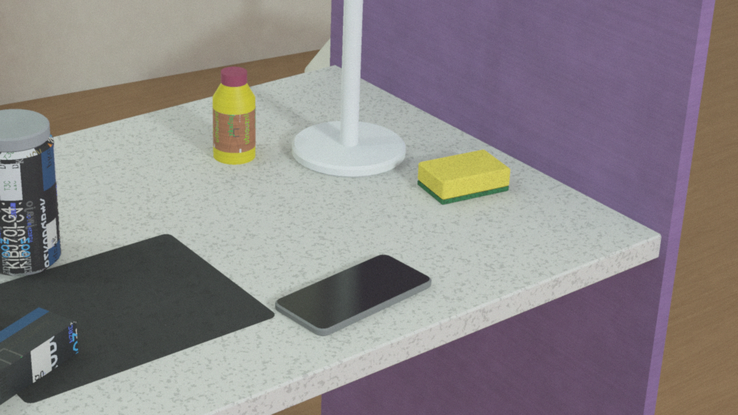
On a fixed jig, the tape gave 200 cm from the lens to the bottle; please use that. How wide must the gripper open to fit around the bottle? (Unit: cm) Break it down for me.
Depth = 200.0 cm (given)
Edge pixels: (213, 115), (255, 115)
Size in pixels = 255 − 213 = 42 px
Focal length ≈ 1510 px
Actual size = depth × size in pixels ÷ focal length = 200.0 × 42 ÷ 1510 = 5.6 cm
